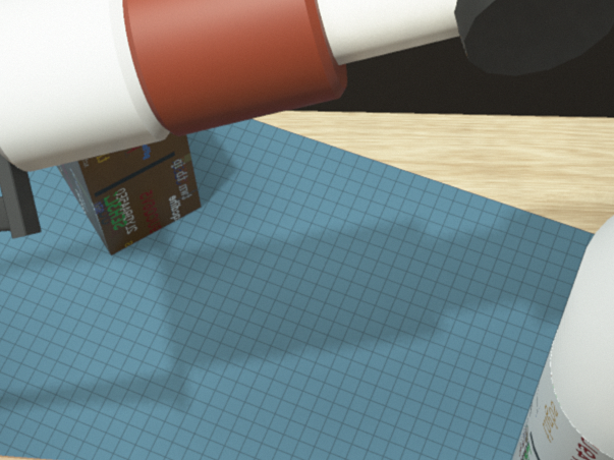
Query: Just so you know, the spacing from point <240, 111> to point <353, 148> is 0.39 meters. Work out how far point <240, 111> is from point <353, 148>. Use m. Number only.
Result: 0.39
